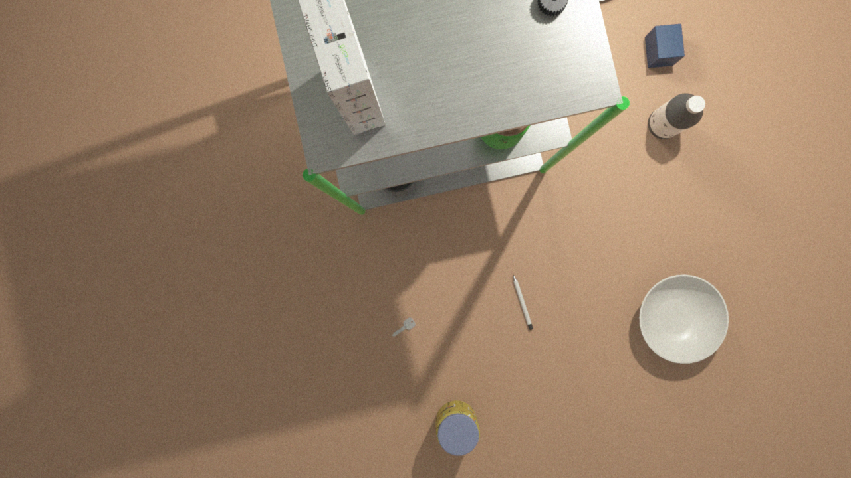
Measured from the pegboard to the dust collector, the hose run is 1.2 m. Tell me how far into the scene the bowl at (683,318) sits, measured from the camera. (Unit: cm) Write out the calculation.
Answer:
Physical span ≈ 17.0 cm
Opposite edges: (644, 299), (723, 338)
Apparent span = √((723 - 644)² + (338 - 299)²) = 88 px
Focal length ≈ 700 px
Depth = focal length × physical span / apparent span = 700 × 17.0 / 88 = 135.2 cm
